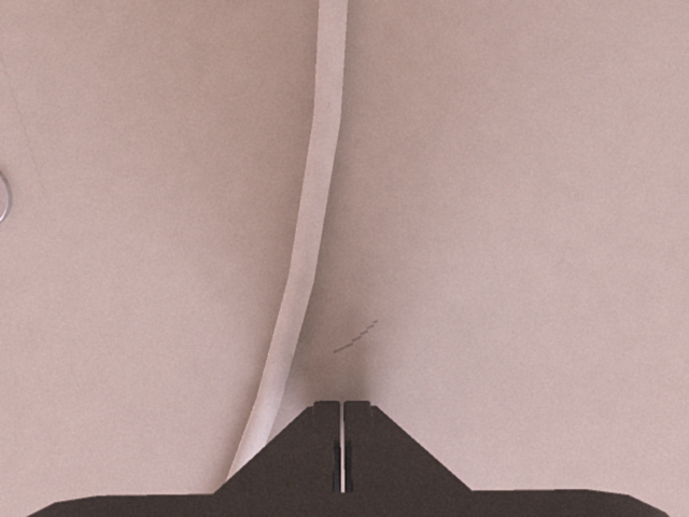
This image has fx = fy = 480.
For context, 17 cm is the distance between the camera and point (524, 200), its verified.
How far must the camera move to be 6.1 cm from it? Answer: Going by the figure you gave, it's 10.9 cm.
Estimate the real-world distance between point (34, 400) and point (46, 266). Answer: Straight line: 5.3 cm.
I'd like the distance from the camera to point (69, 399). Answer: It's 18.2 cm away.
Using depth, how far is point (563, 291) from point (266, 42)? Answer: I get 13.8 cm.
